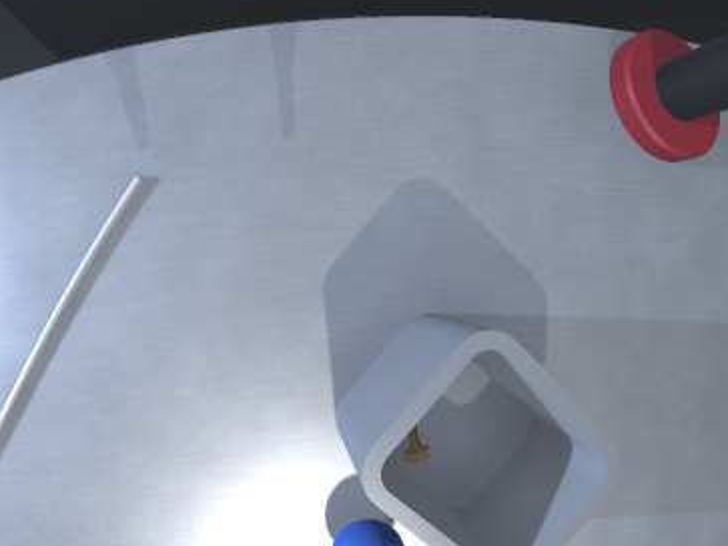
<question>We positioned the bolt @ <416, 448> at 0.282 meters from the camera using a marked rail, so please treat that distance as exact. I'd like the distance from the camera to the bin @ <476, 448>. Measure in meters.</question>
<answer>0.298 meters.</answer>
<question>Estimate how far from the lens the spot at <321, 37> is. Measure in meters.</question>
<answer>It's 0.285 meters away.</answer>
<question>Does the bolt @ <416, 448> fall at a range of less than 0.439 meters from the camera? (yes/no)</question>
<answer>yes</answer>
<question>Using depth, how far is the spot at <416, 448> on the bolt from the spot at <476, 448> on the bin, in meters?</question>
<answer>It comes to 0.041 meters.</answer>
